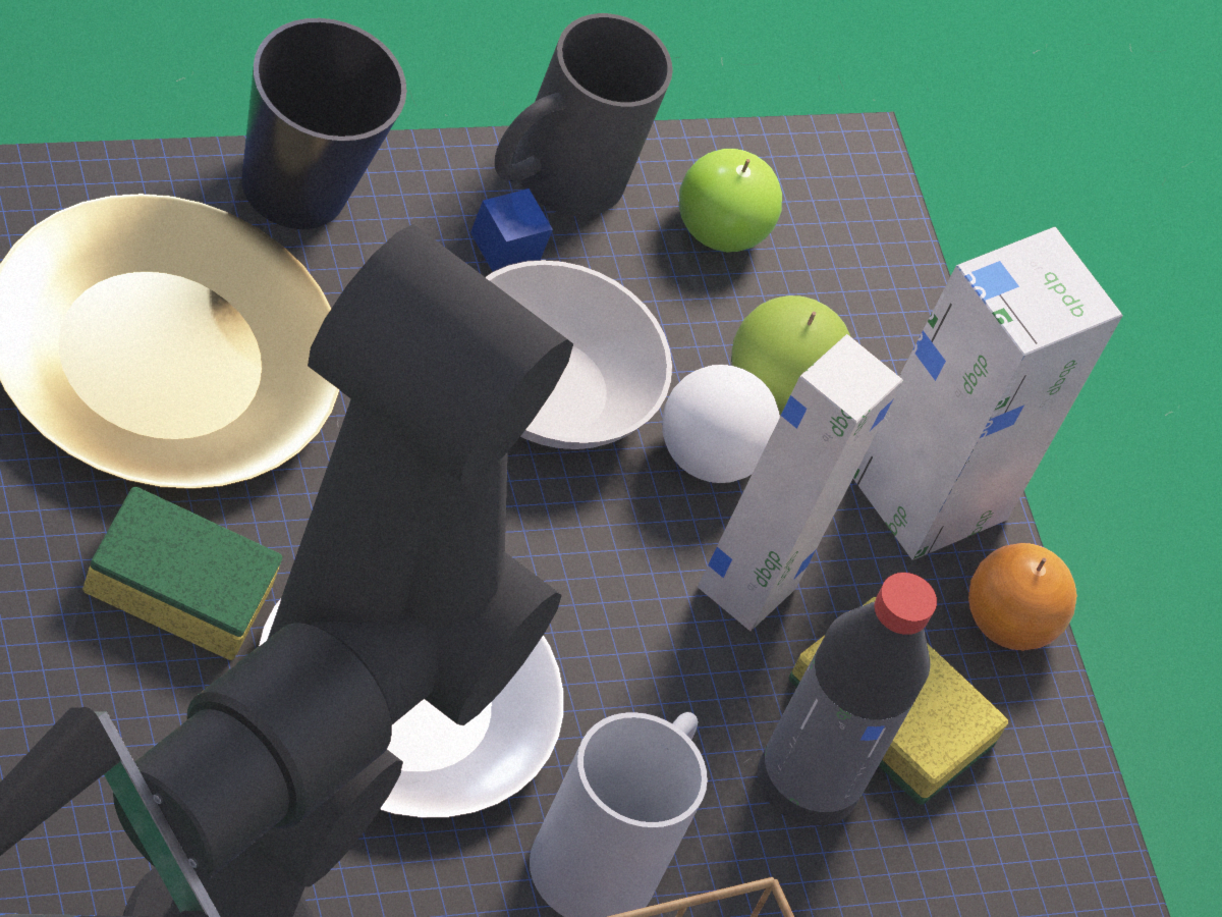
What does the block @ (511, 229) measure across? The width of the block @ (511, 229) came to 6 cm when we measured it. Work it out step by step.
Physical size = 6.0 cm (from the question)
There's nothing to calculate: the width is 6.0 cm.
